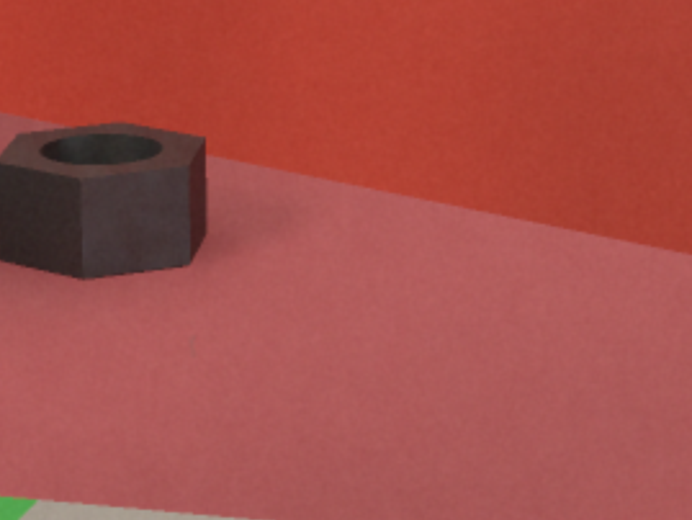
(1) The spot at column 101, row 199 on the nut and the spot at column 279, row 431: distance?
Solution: 6 centimetres
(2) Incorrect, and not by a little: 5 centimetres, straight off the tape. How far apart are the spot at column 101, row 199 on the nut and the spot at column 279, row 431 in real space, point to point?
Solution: 5 centimetres
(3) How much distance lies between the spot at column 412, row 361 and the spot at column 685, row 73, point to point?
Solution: 28 centimetres
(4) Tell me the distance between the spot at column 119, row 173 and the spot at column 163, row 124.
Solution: 33 centimetres
